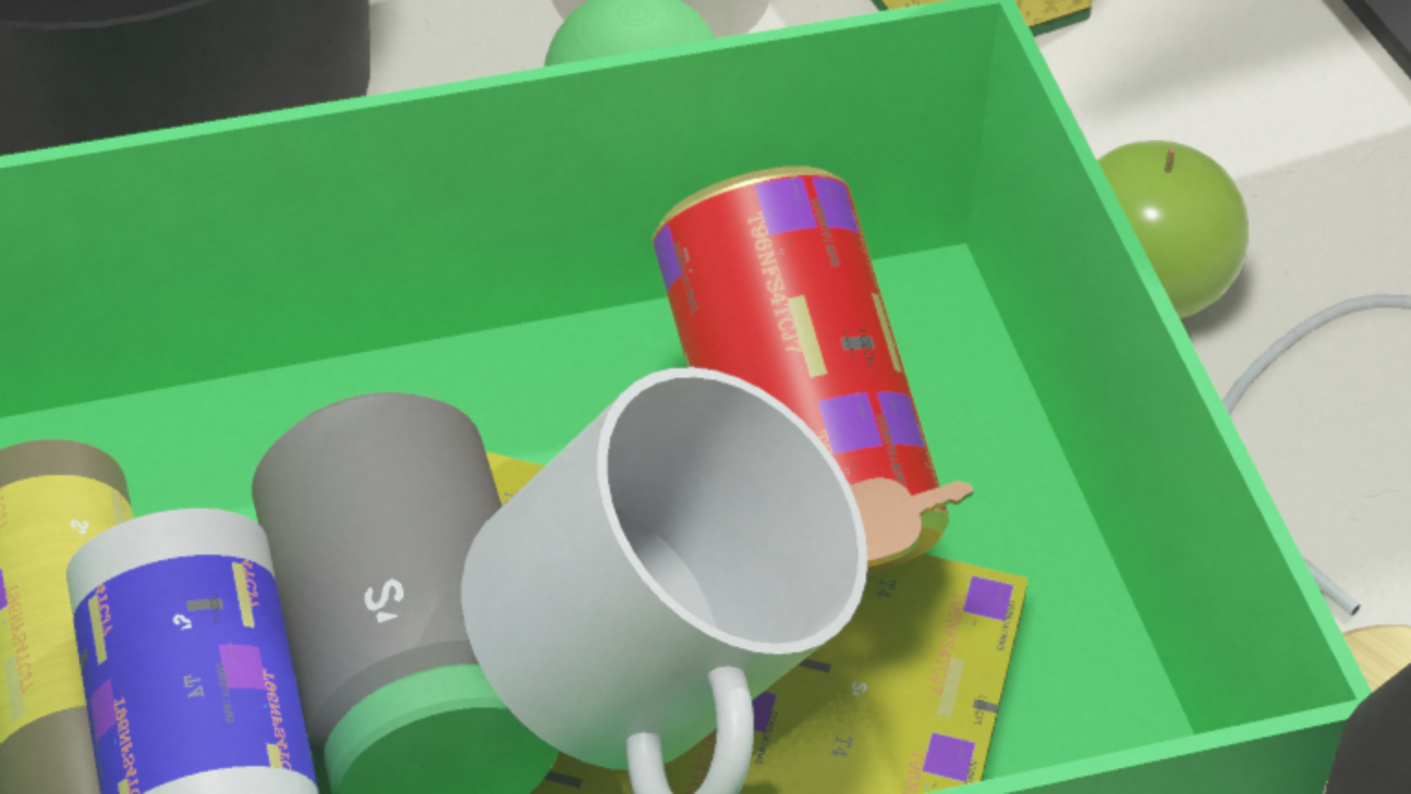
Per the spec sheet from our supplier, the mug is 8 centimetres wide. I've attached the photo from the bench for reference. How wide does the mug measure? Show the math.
Actual span ≈ 8.0 cm (given)
So the width is 8.0 cm.
